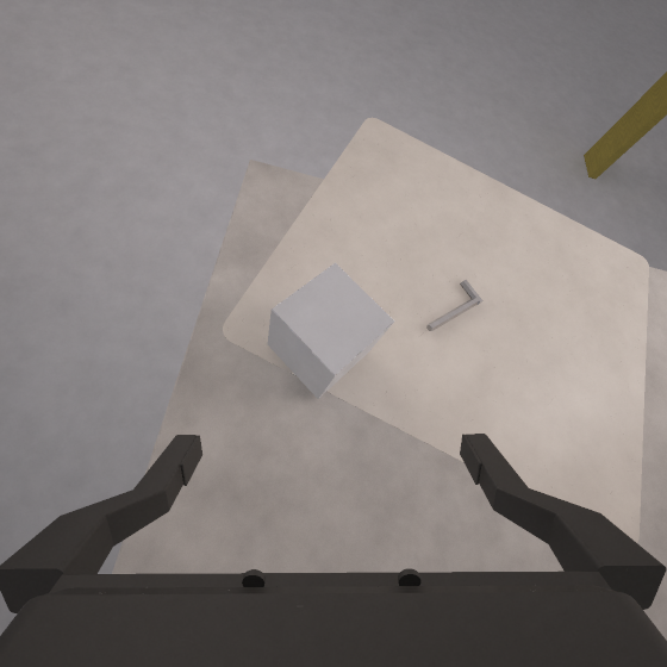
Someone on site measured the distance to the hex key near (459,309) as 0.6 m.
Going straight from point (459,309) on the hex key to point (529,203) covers 0.352 m.
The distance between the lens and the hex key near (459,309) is 0.6 m.
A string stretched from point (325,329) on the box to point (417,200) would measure 0.412 m.
